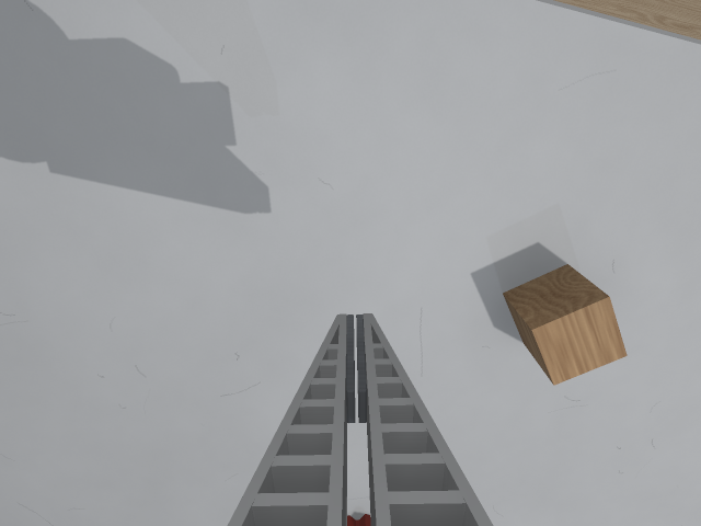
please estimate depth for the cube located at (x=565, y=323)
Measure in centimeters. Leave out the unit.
18.5
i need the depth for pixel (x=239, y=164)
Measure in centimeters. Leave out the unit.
18.7
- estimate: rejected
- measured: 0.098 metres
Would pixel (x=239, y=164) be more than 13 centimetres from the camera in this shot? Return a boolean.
false
